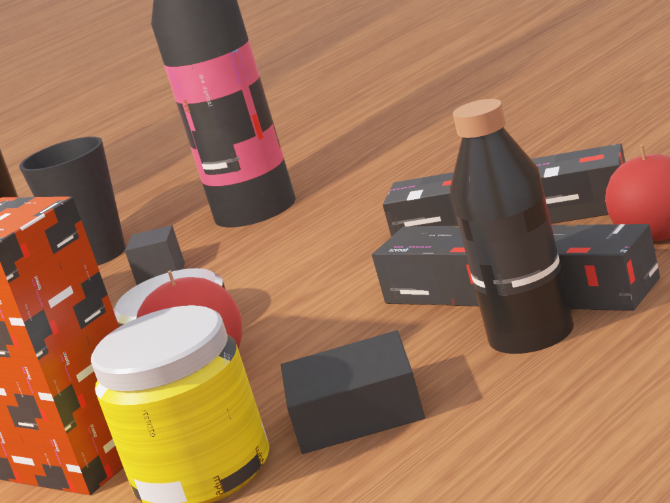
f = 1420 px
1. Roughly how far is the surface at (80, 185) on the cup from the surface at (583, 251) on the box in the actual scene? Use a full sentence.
A straight line from the surface at (80, 185) on the cup to the surface at (583, 251) on the box would be 49.2cm long.
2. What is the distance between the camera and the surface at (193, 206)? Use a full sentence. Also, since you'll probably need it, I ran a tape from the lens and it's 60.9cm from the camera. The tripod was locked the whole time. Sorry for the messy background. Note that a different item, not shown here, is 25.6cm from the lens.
In camera coordinates, the surface at (193, 206) has a depth of 60.9cm.
